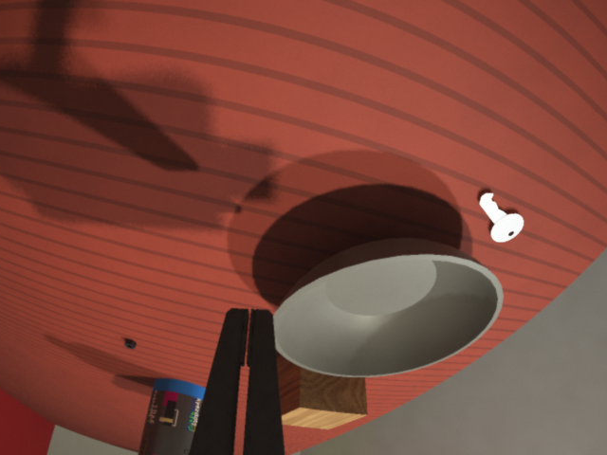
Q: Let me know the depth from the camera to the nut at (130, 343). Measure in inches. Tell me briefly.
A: 9.4 in, roughly.
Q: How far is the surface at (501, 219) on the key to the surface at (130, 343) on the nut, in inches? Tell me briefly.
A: Just about 11.1 in.
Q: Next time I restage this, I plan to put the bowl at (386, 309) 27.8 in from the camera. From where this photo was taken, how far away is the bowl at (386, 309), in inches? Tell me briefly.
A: About 7.5 in.
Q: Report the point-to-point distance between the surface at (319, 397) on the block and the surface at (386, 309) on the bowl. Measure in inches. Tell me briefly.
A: Roughly 2.9 in.
